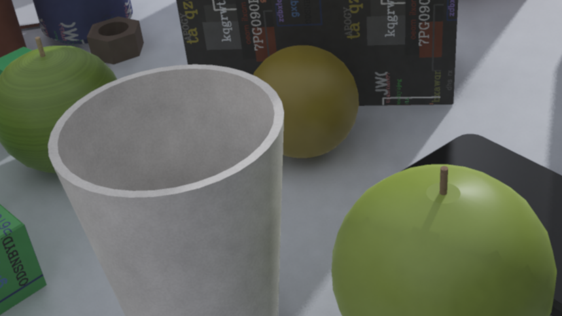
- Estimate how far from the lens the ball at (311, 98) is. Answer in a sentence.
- The depth is 36.3 cm.
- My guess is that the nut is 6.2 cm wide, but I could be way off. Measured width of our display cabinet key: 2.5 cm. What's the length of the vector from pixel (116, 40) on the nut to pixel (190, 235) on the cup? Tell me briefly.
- Around 29.4 cm.
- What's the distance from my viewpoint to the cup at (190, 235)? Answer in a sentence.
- It's about 23.1 cm away.
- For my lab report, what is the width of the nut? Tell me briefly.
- About 3.5 cm.
